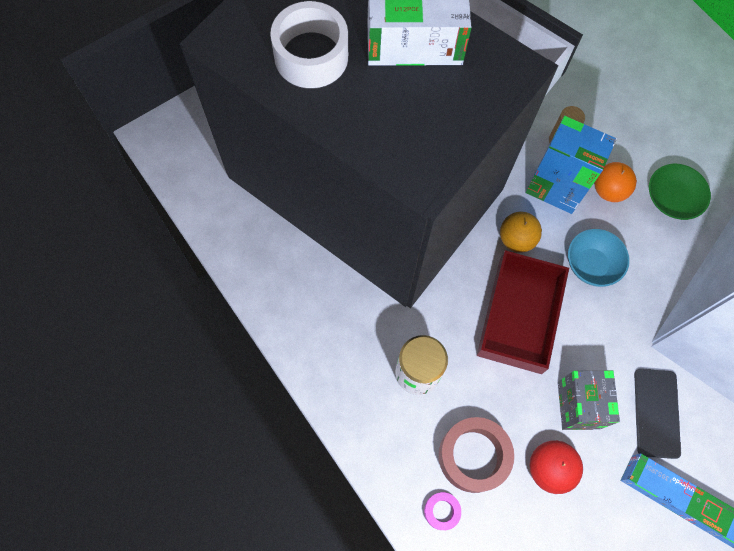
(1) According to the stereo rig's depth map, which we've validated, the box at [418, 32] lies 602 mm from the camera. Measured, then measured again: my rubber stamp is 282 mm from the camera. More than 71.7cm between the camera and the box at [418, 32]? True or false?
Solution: false
